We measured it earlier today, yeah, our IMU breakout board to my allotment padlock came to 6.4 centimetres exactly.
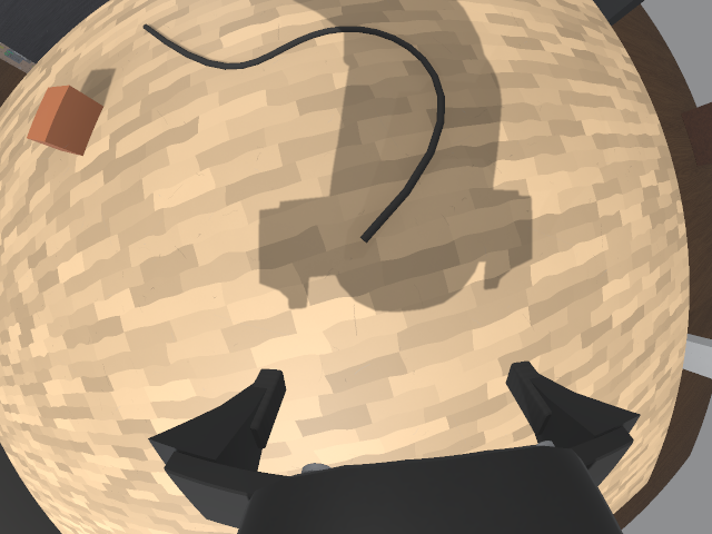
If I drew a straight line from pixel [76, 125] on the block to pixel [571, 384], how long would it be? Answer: 32.8 centimetres.
